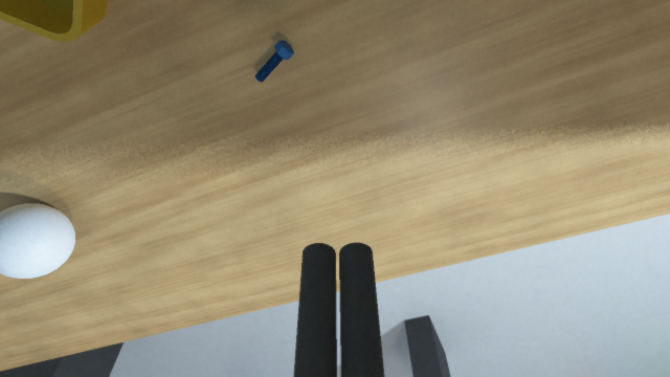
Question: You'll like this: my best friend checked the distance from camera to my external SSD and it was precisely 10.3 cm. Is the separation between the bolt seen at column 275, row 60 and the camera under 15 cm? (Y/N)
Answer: N

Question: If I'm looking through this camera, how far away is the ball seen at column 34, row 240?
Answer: about 22.1 cm

